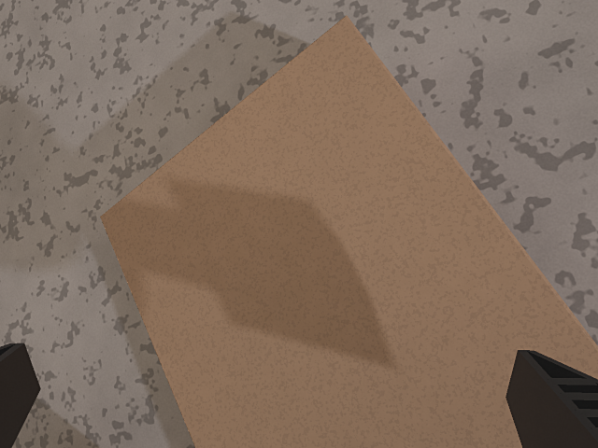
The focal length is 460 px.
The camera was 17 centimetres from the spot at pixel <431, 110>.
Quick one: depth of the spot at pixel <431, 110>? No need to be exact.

17 centimetres.

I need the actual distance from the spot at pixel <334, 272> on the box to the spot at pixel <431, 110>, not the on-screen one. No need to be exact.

~8 centimetres.

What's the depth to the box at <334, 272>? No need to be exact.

~13 centimetres.

